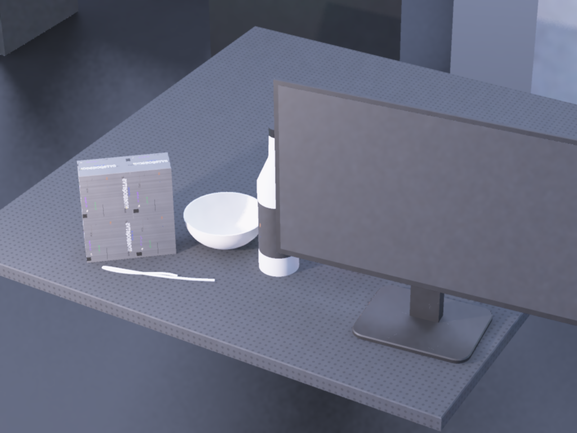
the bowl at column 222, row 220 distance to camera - 306 cm.
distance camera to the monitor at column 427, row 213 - 265 cm.
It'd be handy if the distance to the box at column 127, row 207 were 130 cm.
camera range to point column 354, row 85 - 357 cm.
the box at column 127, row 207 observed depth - 291 cm.
